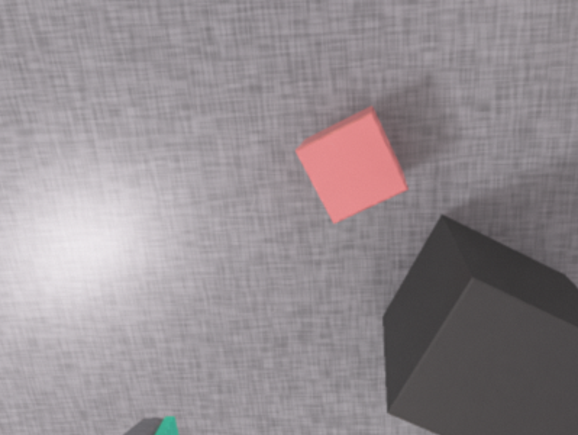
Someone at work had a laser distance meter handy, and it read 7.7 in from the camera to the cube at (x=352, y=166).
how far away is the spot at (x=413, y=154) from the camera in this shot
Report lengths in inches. Roughly 8.8 in.
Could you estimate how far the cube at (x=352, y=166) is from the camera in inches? 7.7 in.
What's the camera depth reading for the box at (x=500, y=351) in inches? Roughly 6.4 in.
